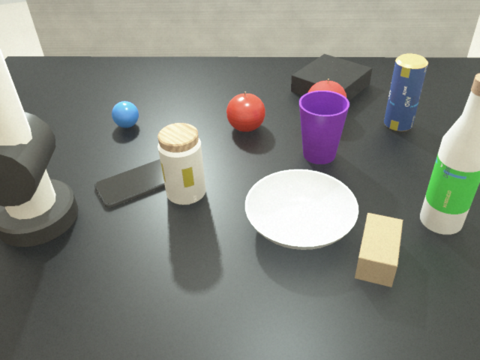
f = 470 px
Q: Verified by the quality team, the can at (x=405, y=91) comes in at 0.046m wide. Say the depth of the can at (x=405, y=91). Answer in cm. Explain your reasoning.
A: Physical size = 4.6 cm (from the question)
Edges: (390, 89), (419, 96)
Size in pixels = √((419 - 390)² + (96 - 89)²) = 30 px
Depth = focal length × physical size / size in pixels = 470 × 4.6 / 30 = 72.1 cm
